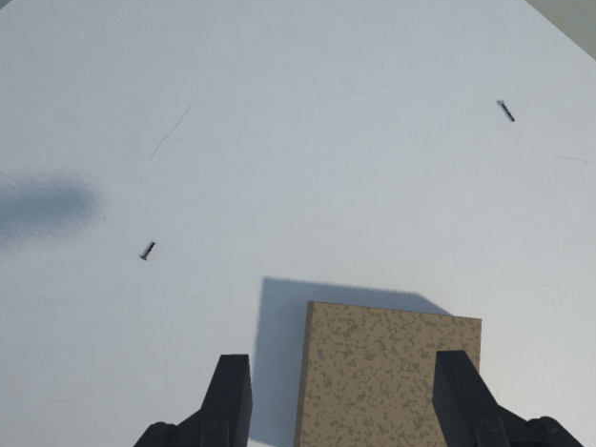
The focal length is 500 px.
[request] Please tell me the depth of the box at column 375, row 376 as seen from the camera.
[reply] roughly 38.6 cm
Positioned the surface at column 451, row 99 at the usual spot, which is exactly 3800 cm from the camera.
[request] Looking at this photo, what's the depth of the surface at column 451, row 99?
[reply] 3800 cm can't be right. It looks like about 49 cm.
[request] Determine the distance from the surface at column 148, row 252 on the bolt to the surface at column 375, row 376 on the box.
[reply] roughly 22.5 cm
